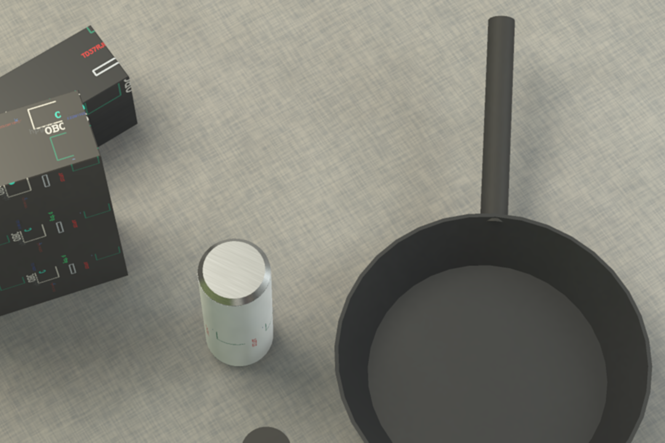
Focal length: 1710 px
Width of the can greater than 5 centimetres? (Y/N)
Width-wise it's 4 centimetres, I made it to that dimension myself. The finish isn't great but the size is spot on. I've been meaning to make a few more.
N
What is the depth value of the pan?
About 105 centimetres
